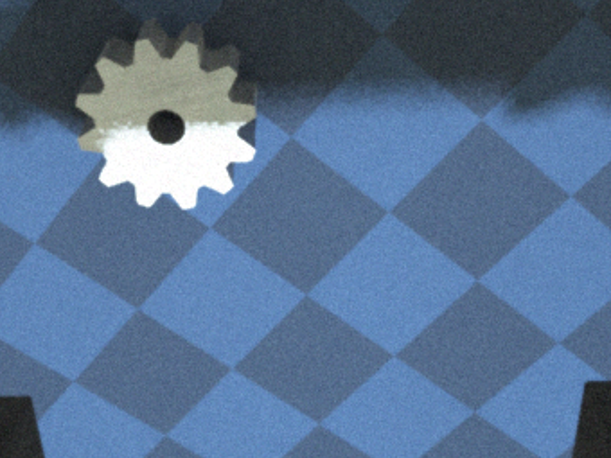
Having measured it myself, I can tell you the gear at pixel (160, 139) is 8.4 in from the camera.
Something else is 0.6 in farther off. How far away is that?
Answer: 9 in
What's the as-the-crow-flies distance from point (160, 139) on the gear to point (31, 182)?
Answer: about 1.6 in
